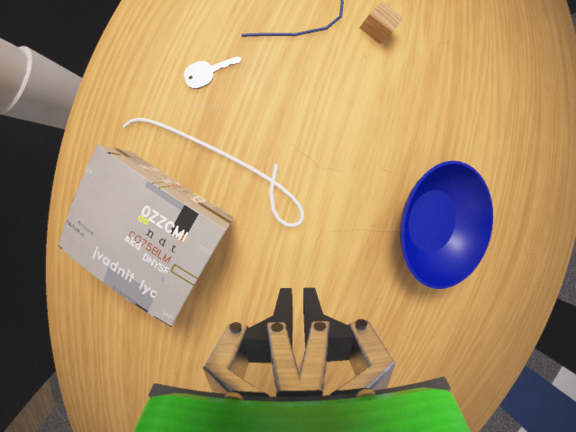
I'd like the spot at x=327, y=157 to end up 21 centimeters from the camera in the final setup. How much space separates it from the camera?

roughly 24 centimeters

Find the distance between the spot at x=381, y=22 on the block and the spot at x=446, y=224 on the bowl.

roughly 22.6 centimeters

